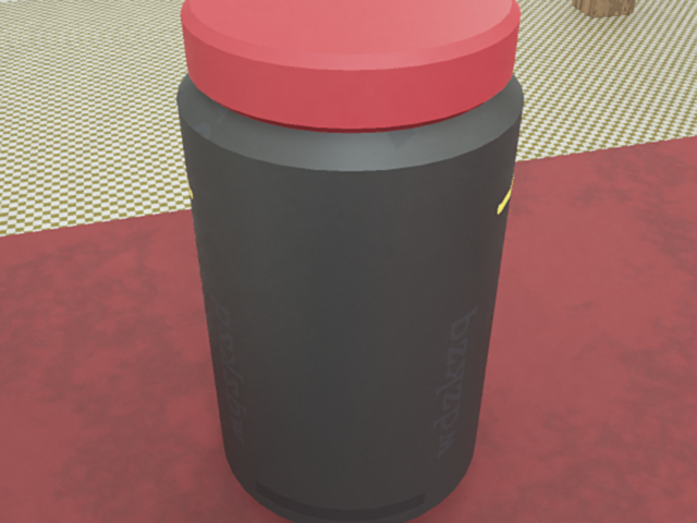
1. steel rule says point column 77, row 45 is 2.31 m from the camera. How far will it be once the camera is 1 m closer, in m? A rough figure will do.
1.31 m
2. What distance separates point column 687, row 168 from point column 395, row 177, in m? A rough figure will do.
Approximately 0.22 m
